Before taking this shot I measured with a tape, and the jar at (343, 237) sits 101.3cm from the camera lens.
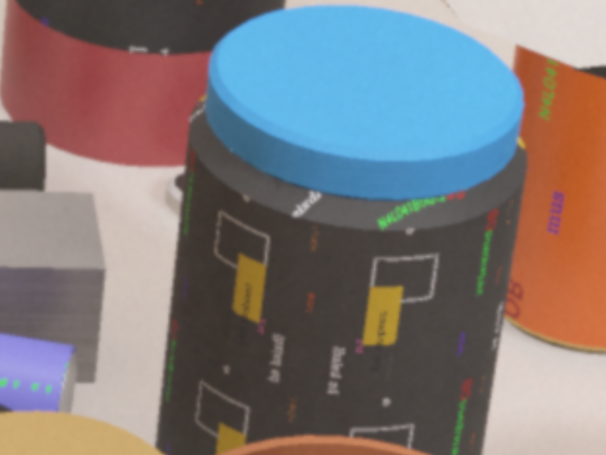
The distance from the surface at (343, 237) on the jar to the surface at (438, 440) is 7.6cm.
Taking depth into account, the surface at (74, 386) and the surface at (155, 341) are 5.9cm apart.
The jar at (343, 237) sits 101.3cm from the camera.
